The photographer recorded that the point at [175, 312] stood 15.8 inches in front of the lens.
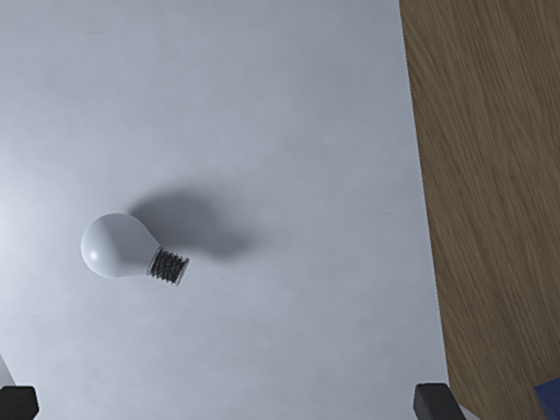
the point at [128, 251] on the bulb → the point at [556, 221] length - 54.8 inches
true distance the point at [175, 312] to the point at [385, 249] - 8 inches
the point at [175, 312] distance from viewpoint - 15.8 inches
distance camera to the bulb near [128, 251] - 13.1 inches
